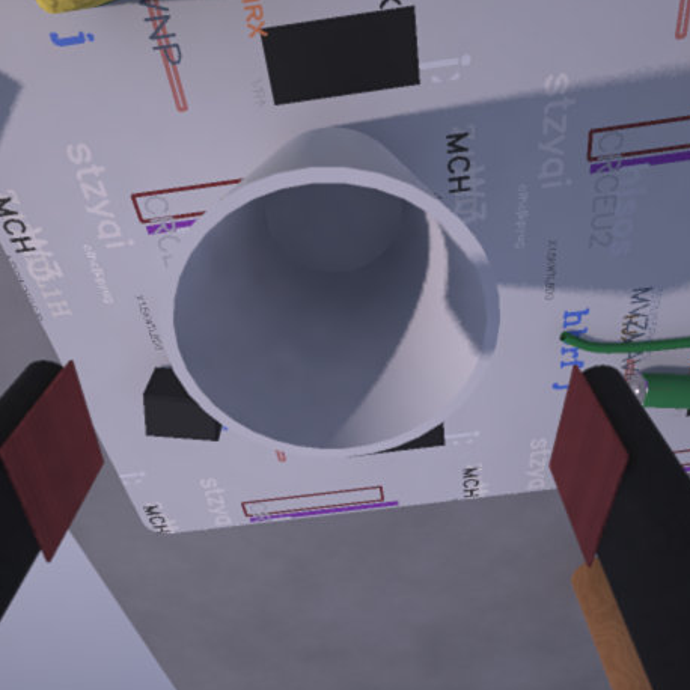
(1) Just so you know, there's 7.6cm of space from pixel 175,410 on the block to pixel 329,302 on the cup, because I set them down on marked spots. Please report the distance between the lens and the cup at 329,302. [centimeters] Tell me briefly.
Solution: Depth: 19.3cm.
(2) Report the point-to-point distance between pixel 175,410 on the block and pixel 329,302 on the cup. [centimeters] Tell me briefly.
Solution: According to the information above, 7.6cm.
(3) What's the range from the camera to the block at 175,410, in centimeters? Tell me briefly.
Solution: That's 22cm.
